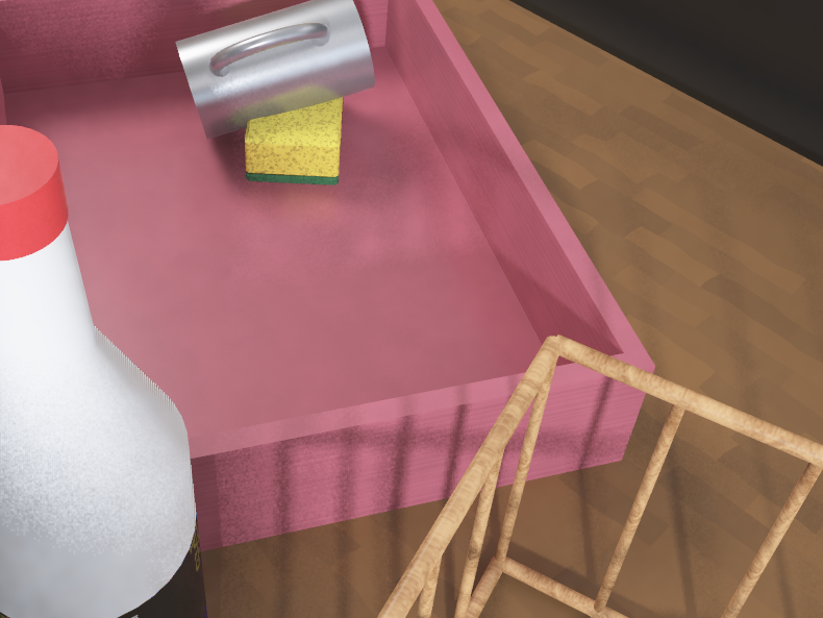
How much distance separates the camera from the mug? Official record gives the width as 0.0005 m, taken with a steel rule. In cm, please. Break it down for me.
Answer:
0.0005 m can't be right, so I'll go by the picture.
Physical size: about 6.1 cm
Opposite edges: (263, 15), (292, 109)
Size in pixels = sqrt((292 - 263)^2 + (109 - 15)^2) = 98 px
Focal length: about 1110 px
Depth = focal length * physical size / size in pixels = 1110 * 6.1 / 98 = 69.1 cm
